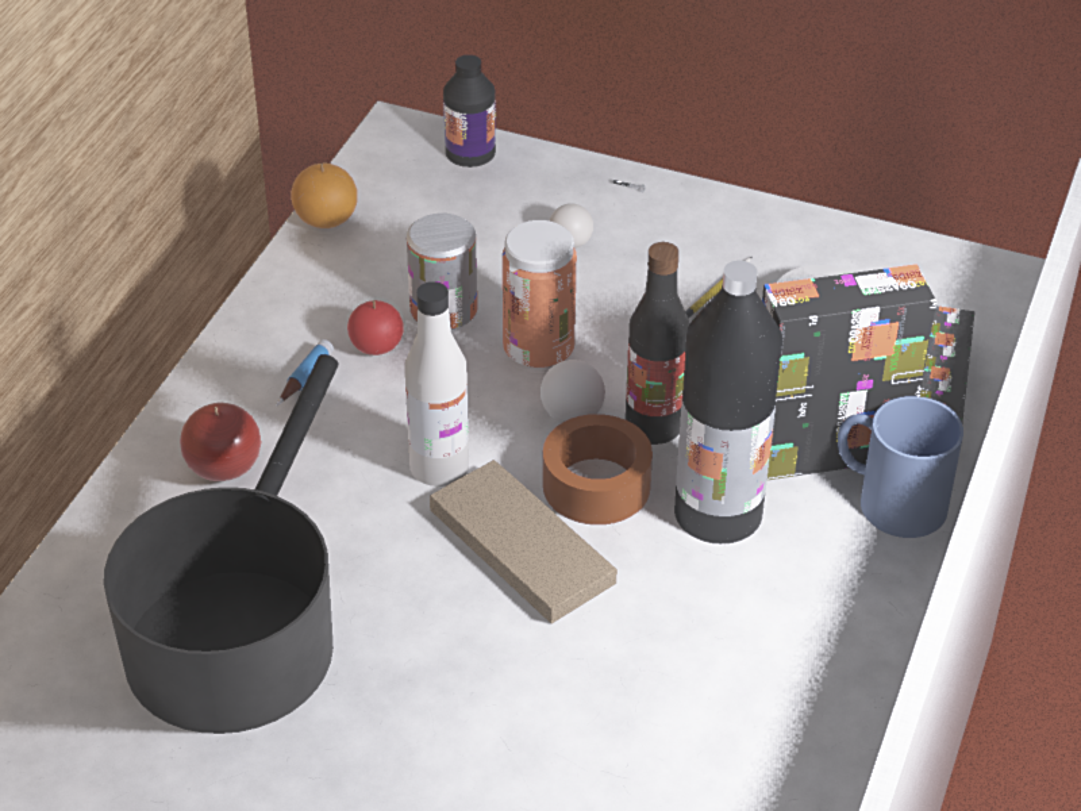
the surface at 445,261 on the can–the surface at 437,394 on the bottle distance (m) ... 0.23
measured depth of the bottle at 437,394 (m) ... 2.03
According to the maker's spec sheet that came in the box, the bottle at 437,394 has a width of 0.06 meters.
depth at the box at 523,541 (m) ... 2.03
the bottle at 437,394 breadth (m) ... 0.06
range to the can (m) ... 2.22
